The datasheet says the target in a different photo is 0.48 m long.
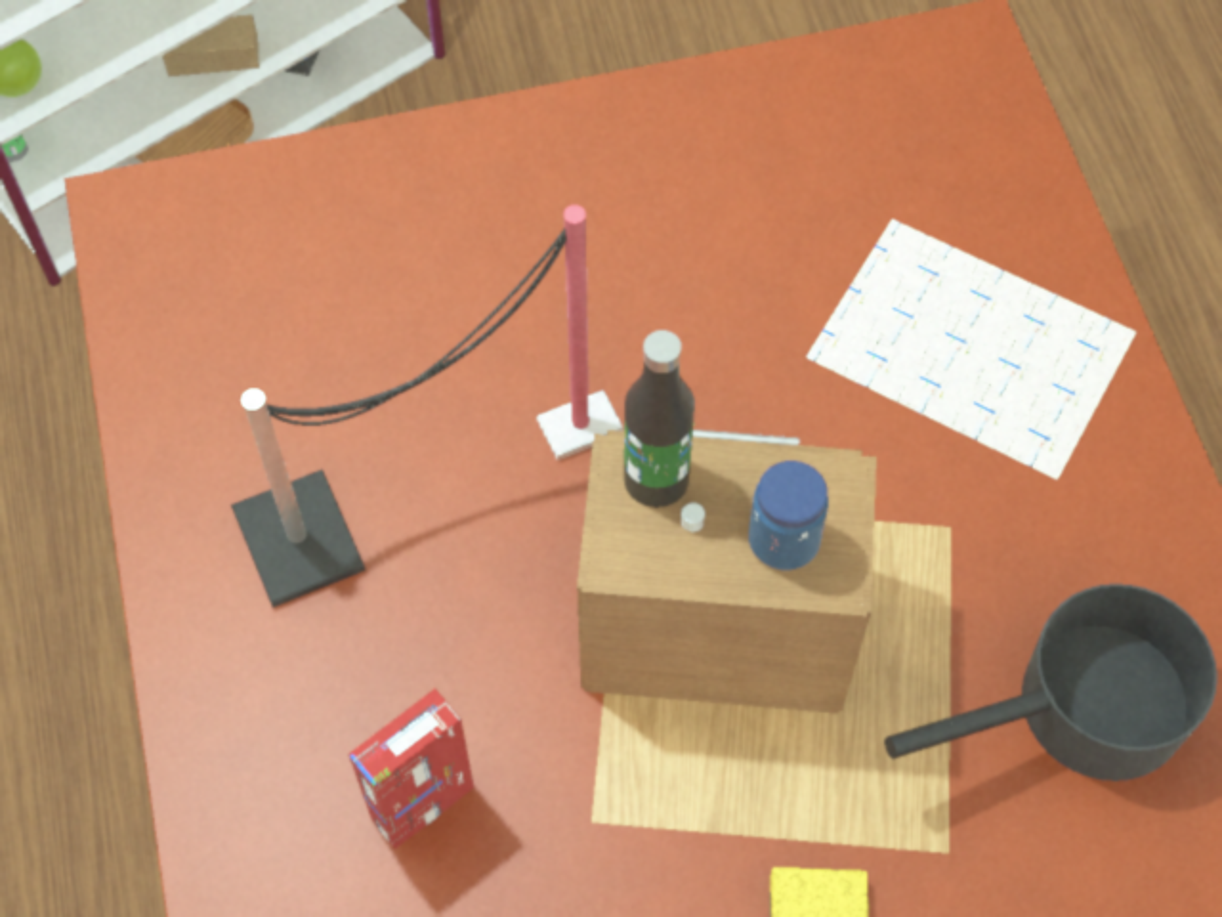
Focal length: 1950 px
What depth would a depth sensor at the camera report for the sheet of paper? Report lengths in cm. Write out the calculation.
Actual size ≈ 29.5 cm
Opposite edges: (851, 286), (1095, 405)
Size in pixels = √((1095 - 851)² + (405 - 286)²) = 271 px
Depth = focal length · actual size / size in pixels = 1950 · 29.5 / 271 = 212.3 cm
